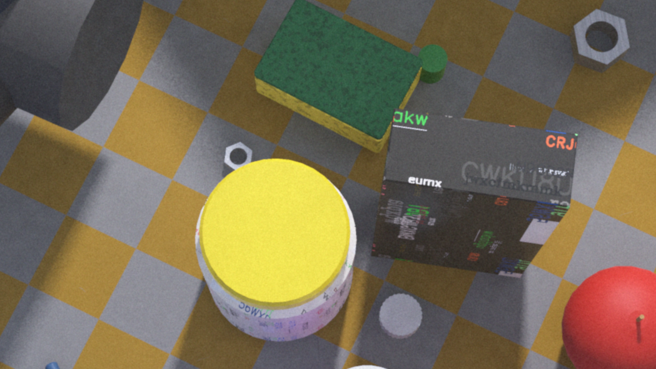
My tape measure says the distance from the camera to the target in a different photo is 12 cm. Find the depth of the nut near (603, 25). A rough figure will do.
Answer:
Approx. 90 cm.
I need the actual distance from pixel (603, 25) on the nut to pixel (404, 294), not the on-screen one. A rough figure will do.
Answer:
Approx. 21 cm.
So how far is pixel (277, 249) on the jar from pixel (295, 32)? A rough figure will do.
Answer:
Approx. 17 cm.
